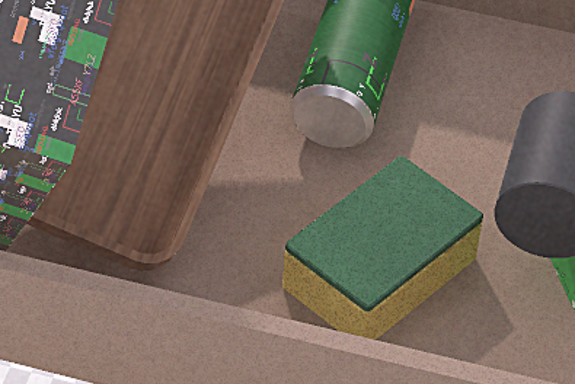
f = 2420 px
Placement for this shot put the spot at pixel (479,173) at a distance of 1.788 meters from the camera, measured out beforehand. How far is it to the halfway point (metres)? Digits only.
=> 0.894
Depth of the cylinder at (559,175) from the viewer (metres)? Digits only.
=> 1.6
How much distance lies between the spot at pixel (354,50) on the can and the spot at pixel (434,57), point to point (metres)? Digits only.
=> 0.109
